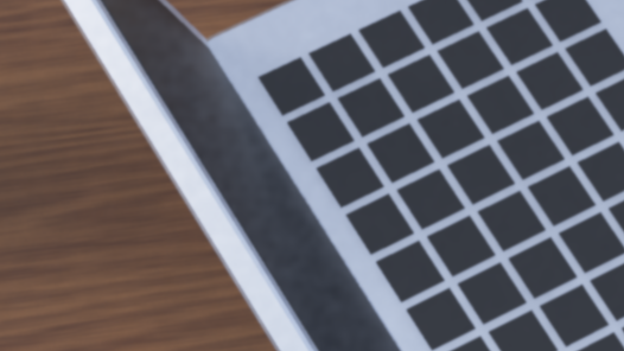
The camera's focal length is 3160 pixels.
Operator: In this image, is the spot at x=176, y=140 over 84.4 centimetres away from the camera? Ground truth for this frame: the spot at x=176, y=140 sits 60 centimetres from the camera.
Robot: No
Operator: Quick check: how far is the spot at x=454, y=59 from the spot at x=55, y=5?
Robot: The distance from the spot at x=454, y=59 to the spot at x=55, y=5 is 9.8 centimetres.
